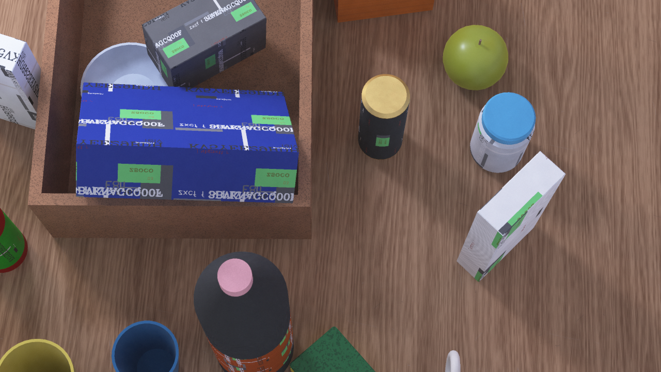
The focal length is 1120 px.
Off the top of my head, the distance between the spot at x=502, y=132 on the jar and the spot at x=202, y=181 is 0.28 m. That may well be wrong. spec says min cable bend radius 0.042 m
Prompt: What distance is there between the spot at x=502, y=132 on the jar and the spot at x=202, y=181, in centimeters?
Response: About 33.6cm

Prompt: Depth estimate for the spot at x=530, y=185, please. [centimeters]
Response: About 113.5cm

